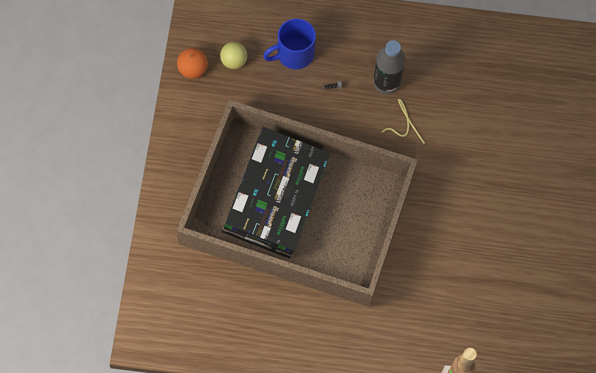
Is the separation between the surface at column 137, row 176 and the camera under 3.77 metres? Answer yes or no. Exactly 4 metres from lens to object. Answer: no
